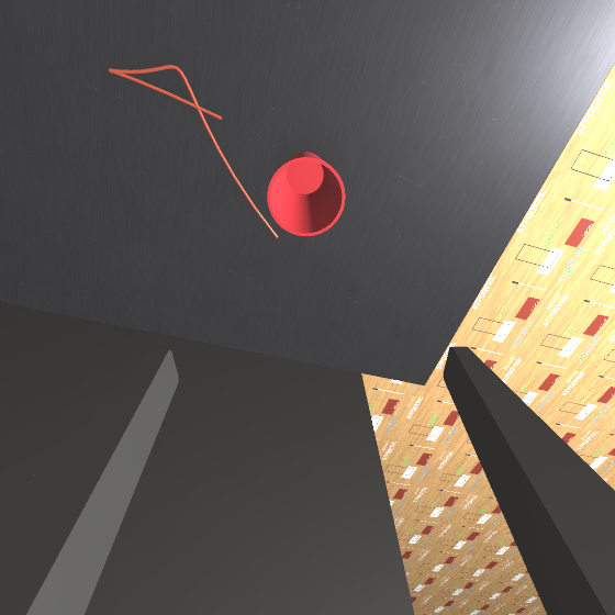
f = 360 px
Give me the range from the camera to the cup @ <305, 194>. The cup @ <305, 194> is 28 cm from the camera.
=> 28 cm
